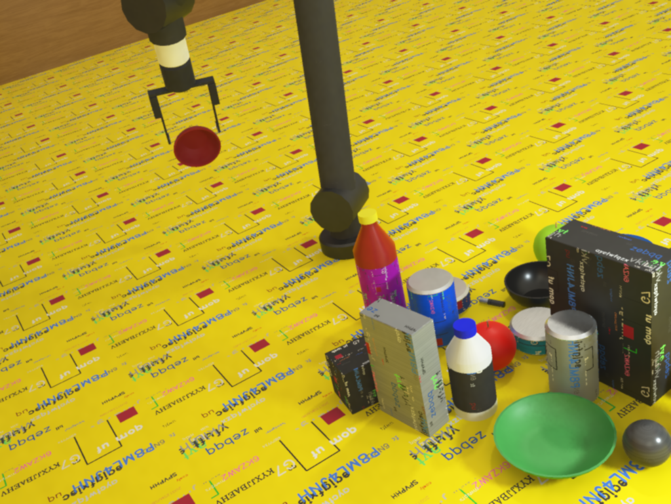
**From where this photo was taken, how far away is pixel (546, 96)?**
205.7 cm

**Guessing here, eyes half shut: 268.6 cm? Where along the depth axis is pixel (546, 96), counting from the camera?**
205.7 cm

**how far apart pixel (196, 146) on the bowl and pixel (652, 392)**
100.6 cm

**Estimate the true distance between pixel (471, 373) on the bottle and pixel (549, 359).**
10.9 cm

